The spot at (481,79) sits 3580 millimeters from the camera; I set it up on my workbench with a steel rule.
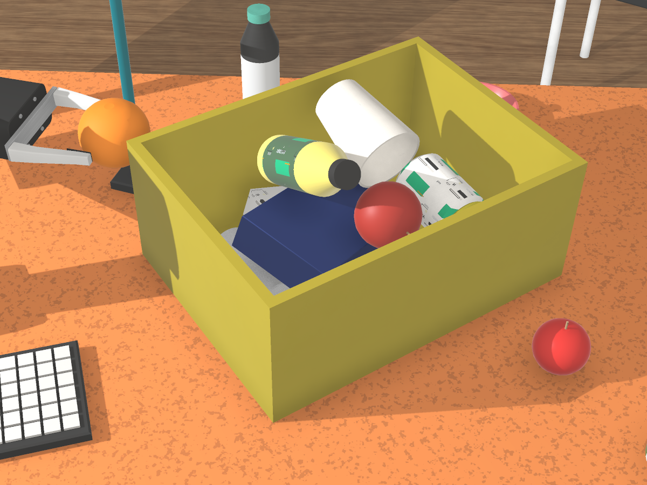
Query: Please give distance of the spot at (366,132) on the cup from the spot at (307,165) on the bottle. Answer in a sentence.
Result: The segment joining the spot at (366,132) on the cup and the spot at (307,165) on the bottle has a length of 146 millimeters.
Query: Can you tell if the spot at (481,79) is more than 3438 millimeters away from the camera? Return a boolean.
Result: True
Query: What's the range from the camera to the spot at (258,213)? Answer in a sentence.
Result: Along the camera's viewing axis, the spot at (258,213) is 1244 millimeters out.
